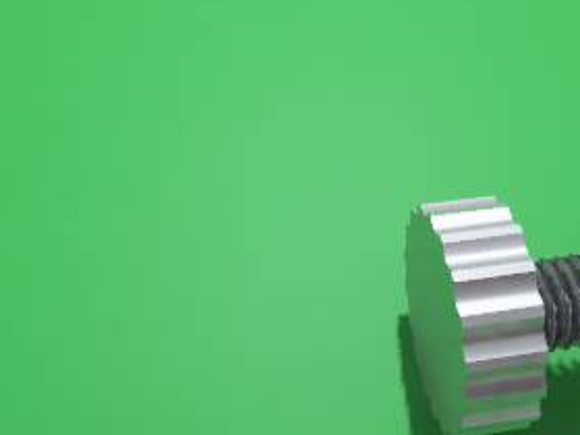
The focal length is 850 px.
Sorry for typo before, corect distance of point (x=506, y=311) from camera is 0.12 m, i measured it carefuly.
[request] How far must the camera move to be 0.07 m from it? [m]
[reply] 0.05 m
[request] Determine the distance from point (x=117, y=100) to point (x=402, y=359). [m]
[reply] approximately 0.087 m
